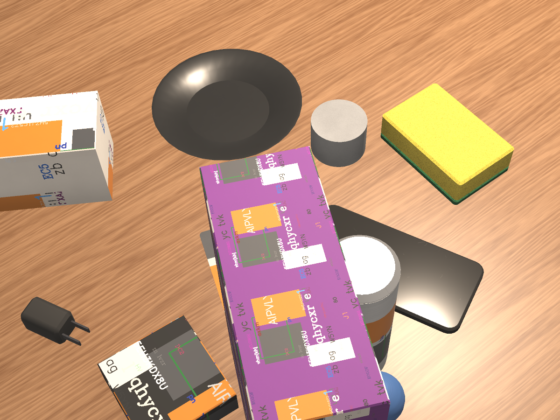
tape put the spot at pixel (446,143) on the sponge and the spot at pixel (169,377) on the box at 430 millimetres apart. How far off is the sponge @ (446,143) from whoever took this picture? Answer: Approx. 1013 millimetres.
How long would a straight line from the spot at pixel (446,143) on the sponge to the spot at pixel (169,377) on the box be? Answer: 430 millimetres.
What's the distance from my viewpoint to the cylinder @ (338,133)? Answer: Approx. 1021 millimetres.
